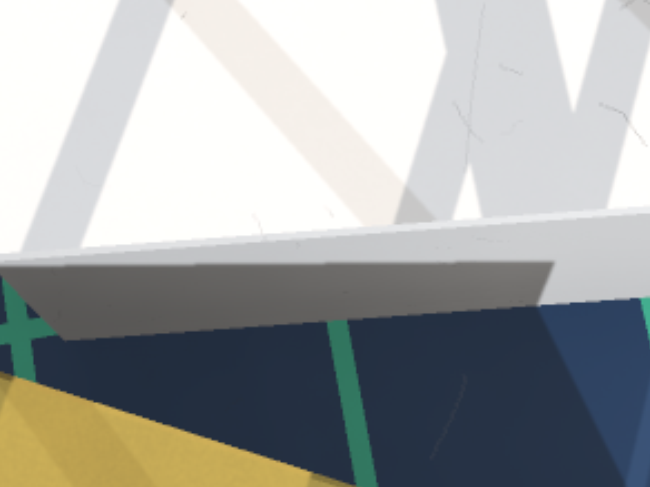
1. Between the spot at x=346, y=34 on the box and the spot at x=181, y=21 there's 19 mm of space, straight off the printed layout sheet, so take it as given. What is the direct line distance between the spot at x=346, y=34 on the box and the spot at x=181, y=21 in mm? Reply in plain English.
Straight-line distance, the spot at x=346, y=34 on the box to the spot at x=181, y=21: 19 mm.
